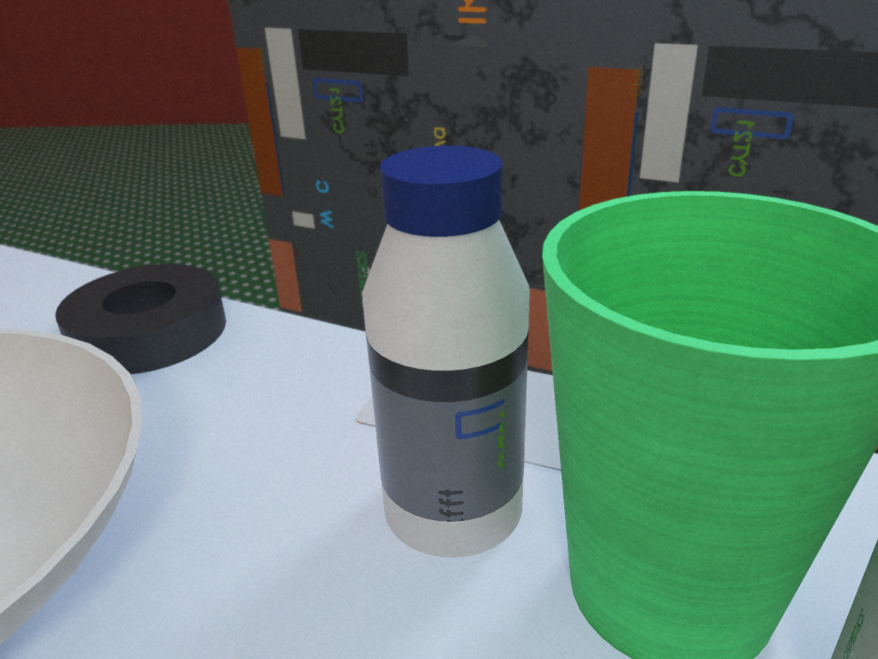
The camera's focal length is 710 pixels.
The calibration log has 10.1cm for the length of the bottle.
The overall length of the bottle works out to 10.1cm.
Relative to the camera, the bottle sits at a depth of 15.1cm.
